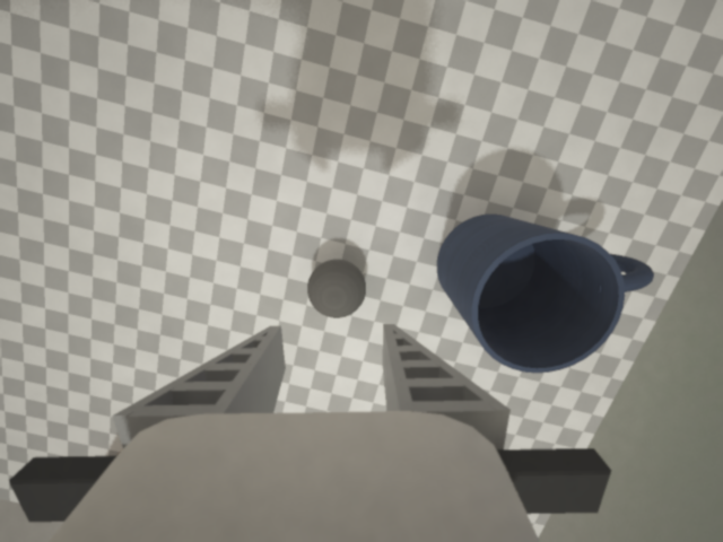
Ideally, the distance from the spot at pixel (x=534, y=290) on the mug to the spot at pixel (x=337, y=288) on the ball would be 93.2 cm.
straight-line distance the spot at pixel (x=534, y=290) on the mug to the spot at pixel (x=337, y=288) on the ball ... 14.5 cm.
